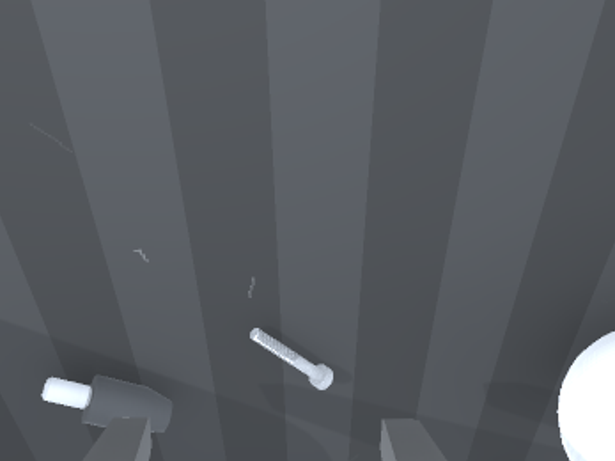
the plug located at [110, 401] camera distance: 14.8 centimetres
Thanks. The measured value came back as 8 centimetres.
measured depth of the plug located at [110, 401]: 8 centimetres
